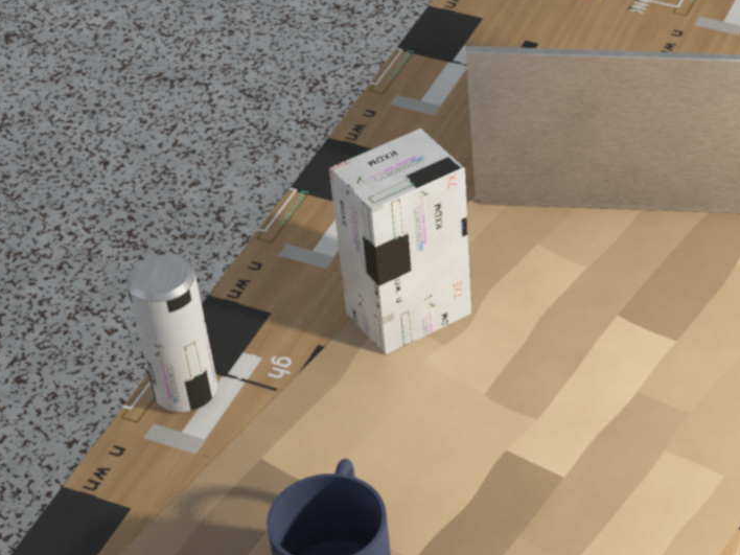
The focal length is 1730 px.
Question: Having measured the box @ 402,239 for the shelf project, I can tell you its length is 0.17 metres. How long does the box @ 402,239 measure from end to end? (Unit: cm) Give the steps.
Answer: Physical span ≈ 17.0 cm (as stated)
So the length is 17.0 cm.
